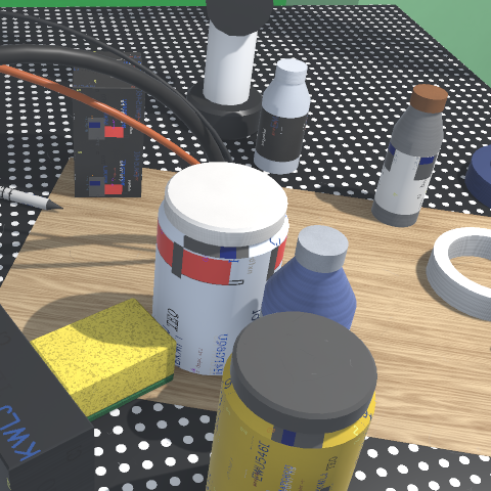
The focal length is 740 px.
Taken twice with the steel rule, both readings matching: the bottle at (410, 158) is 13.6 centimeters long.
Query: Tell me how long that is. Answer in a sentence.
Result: It's 13.6 centimeters, as stated.
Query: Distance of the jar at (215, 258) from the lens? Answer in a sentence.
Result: The depth is 47.2 centimeters.
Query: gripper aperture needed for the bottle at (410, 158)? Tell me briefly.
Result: 4.3 centimeters
